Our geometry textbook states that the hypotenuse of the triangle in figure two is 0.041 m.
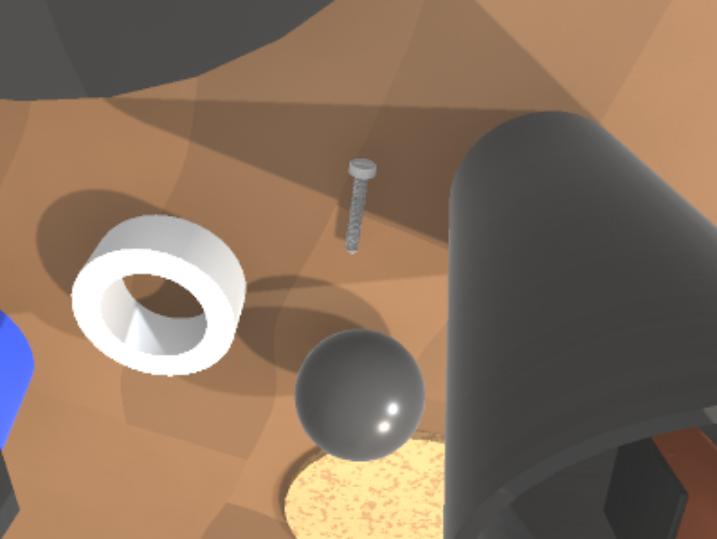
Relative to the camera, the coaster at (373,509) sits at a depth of 0.265 m.
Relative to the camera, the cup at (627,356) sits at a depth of 0.079 m.
